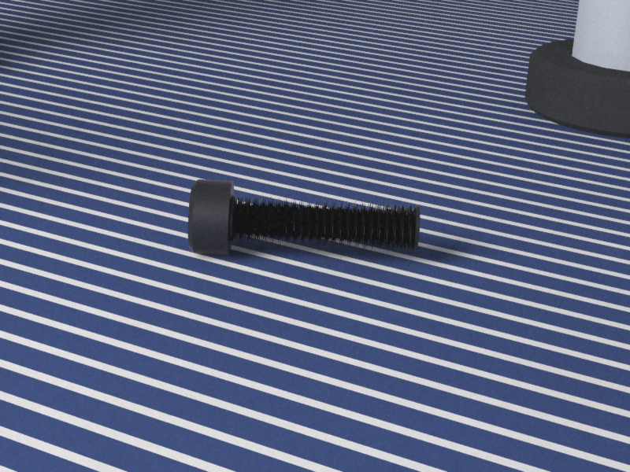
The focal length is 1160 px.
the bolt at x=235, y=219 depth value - 479 millimetres
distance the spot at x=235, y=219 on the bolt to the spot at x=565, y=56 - 322 millimetres
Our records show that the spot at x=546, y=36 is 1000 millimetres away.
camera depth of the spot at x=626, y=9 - 717 millimetres
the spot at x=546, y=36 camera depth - 1000 millimetres
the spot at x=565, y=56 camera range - 760 millimetres
